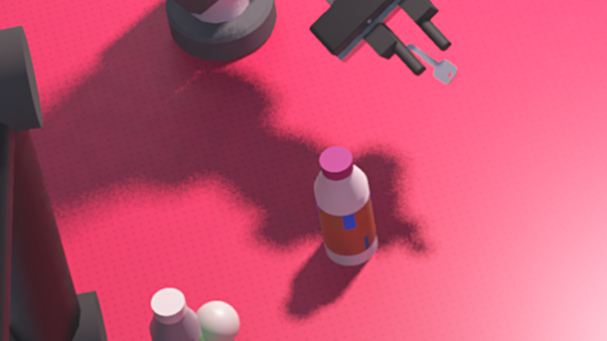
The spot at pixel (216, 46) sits 3.26 m from the camera.
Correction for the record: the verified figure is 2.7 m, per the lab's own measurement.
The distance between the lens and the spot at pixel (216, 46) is 2.7 m.
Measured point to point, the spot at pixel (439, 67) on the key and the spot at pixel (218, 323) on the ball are 0.26 m apart.
